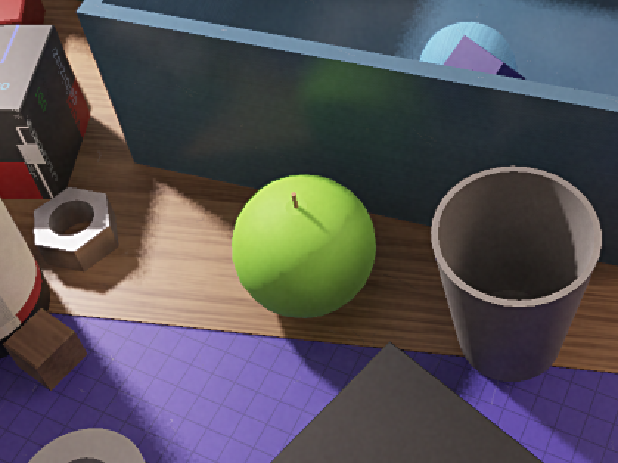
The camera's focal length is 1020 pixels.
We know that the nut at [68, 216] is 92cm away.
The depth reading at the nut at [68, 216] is 92cm.
